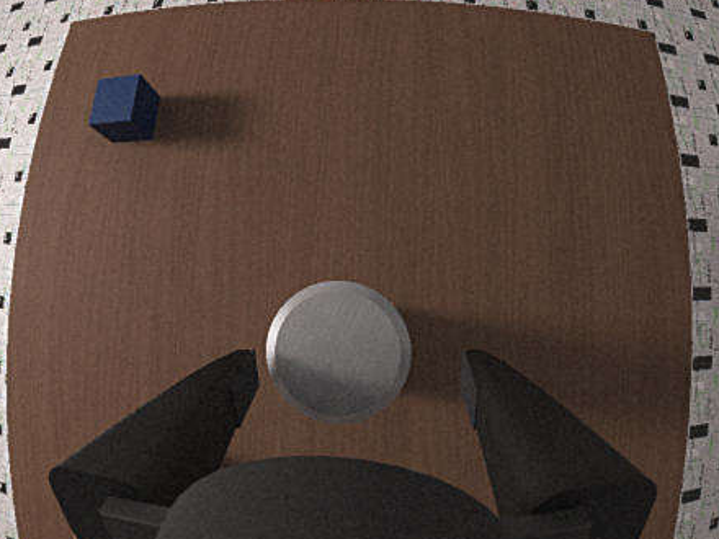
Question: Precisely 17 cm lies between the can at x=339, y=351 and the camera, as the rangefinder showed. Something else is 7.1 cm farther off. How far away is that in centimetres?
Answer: That would be 24.1 cm.

